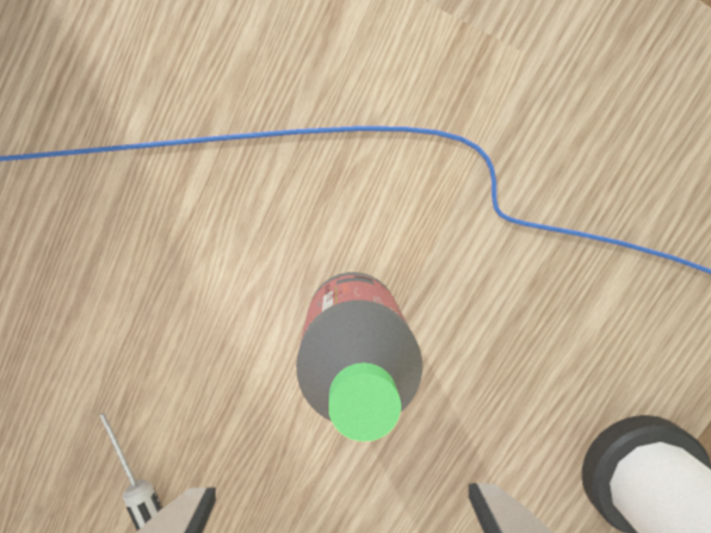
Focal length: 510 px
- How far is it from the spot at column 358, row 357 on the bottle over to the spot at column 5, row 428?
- 12 inches
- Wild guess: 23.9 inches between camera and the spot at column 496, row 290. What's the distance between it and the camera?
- 14.6 inches
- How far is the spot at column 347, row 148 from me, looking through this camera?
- 13.8 inches
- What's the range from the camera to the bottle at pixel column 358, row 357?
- 9.1 inches
